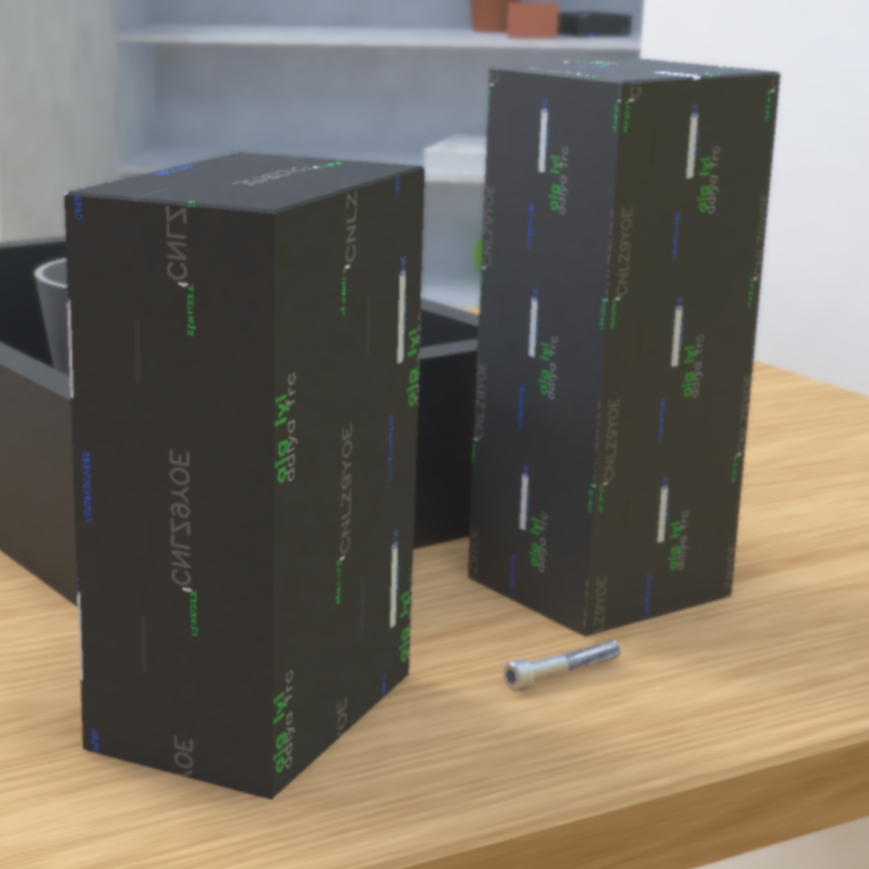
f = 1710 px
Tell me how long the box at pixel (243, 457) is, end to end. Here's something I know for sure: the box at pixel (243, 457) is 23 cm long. From what you told me, 23 cm.
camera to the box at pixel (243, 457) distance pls 55.2 cm.
